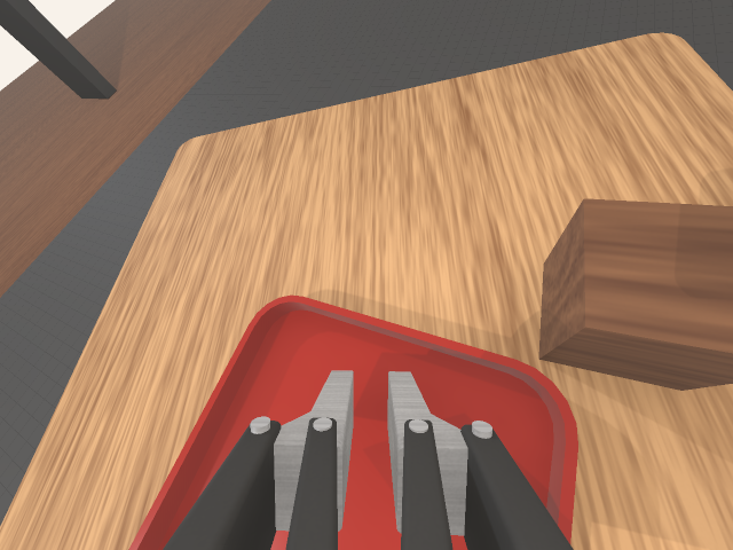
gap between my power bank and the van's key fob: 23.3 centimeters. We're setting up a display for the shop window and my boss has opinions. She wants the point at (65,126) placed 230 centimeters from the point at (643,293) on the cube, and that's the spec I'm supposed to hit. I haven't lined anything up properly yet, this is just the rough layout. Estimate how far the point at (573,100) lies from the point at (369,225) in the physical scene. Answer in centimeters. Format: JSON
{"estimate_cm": 13.9}
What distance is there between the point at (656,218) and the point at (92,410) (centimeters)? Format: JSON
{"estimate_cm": 25}
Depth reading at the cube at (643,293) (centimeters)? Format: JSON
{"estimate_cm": 7.4}
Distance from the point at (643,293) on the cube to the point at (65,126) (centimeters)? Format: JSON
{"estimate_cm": 298.7}
